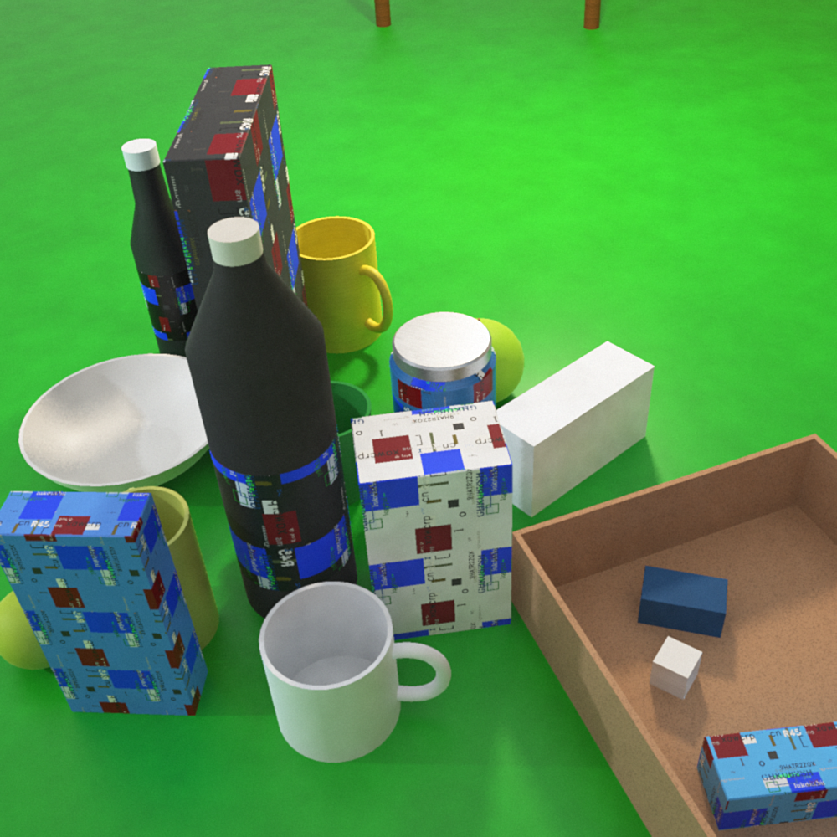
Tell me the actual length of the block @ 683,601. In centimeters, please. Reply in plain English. Somewhere around 5.9 centimeters.
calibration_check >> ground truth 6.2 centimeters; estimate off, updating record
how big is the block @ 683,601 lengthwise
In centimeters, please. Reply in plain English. You said it's 6.2 centimeters.
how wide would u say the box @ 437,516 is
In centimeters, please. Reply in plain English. 10.3 centimeters wide.
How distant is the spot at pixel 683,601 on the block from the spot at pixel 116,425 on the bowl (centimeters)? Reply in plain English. It comes to 56.8 centimeters.
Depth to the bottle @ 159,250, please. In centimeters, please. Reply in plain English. The depth is 94.1 centimeters.
